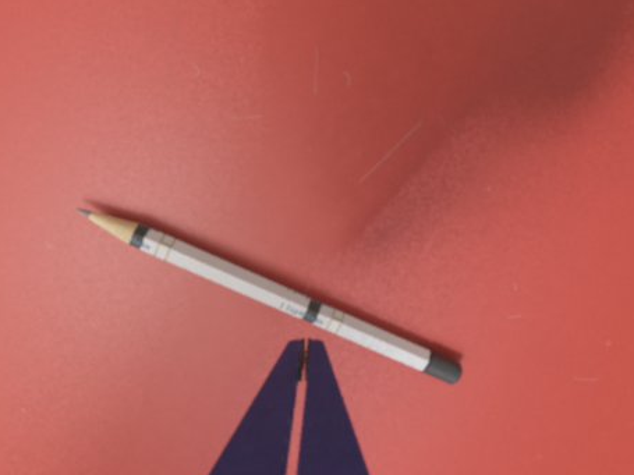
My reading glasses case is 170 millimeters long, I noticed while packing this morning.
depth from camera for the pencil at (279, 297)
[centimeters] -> 17.3 cm
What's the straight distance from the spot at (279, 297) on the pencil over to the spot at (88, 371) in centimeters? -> 7.9 cm
